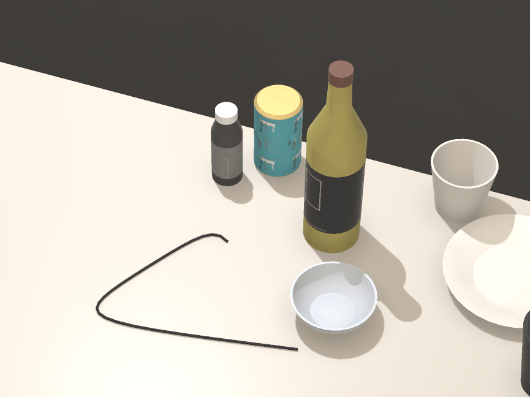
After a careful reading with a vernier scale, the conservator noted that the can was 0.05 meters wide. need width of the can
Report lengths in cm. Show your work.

Actual size ≈ 5.0 cm (from the question)
So the width is 5.0 cm.
